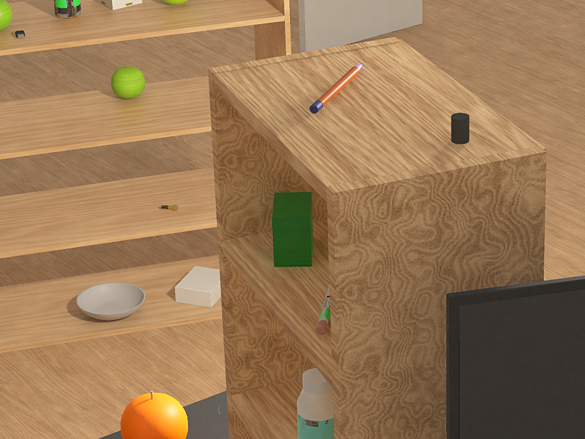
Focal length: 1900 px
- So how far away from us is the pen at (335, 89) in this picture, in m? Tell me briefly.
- The pen at (335, 89) sits 1.81 metres from the camera.
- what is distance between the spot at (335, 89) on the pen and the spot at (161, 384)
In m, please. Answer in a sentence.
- Between the spot at (335, 89) on the pen and the spot at (161, 384), the distance is 2.02 metres.
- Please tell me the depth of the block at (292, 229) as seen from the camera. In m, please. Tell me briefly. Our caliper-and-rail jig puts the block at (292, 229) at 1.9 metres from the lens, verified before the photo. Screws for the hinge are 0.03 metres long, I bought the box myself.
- The depth of the block at (292, 229) is 1.9 metres.
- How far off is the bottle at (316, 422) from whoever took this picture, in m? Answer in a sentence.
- The range from the camera to the bottle at (316, 422) is 1.89 metres.
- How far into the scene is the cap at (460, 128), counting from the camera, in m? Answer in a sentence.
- The z-distance from the camera to the cap at (460, 128) is 1.71 metres.
